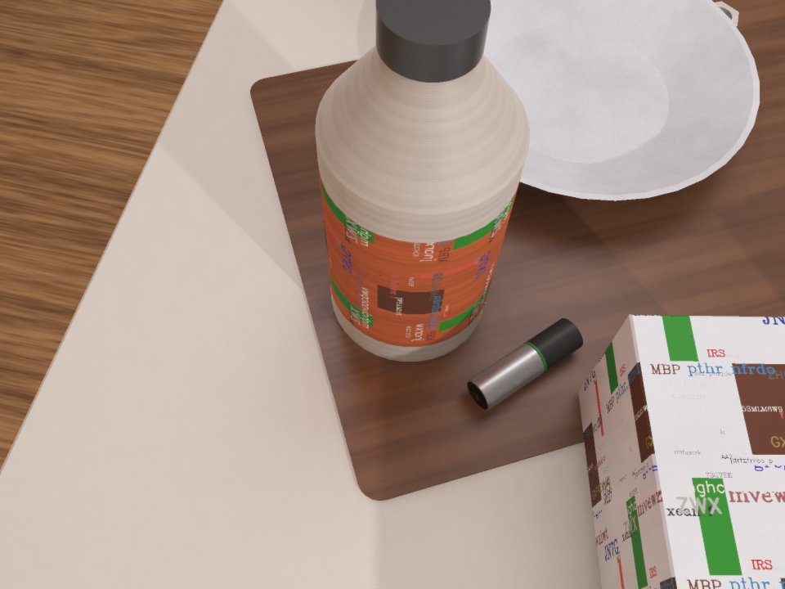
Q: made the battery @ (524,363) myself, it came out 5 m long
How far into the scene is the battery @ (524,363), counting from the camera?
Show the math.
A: 5 m can't be right, so I'll go by the picture.
Physical span ≈ 5.2 cm
Opposite edges: (474, 398), (577, 329)
Apparent span = sqrt((577 - 474)^2 + (398 - 329)^2) = 124 px
Focal length ≈ 760 px
Distance = focal length * physical span / apparent span = 760 * 5.2 / 124 = 31.9 cm
